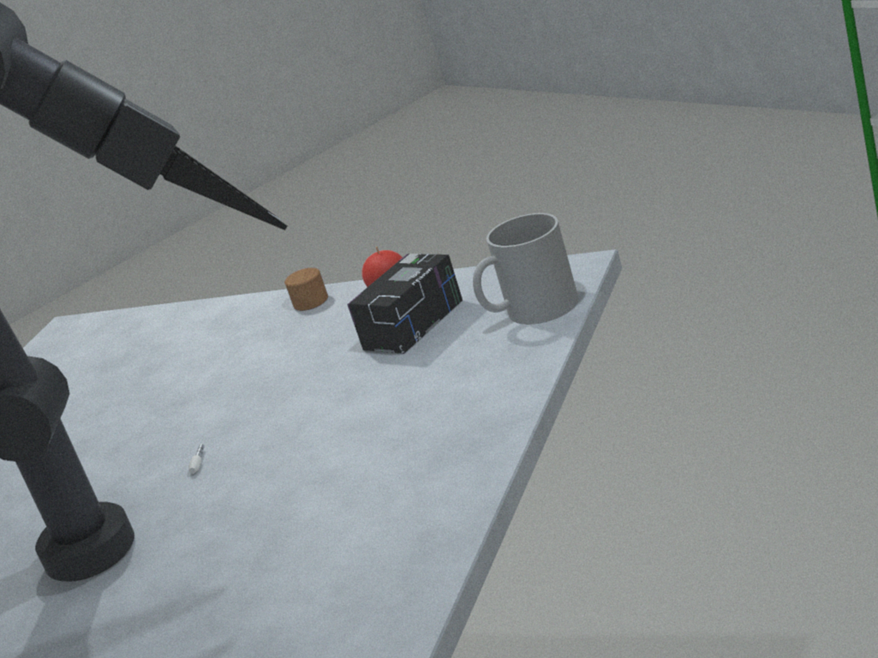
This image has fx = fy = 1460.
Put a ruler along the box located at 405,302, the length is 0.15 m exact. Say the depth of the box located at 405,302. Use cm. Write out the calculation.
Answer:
Real size = 15.0 cm (given)
Opposite edges: (360, 341), (452, 264)
Size in pixels = sqrt((452 - 360)^2 + (341 - 264)^2) = 120 px
Distance from the camera = focal length * real size / size in pixels = 1460 * 15.0 / 120 = 182.5 cm
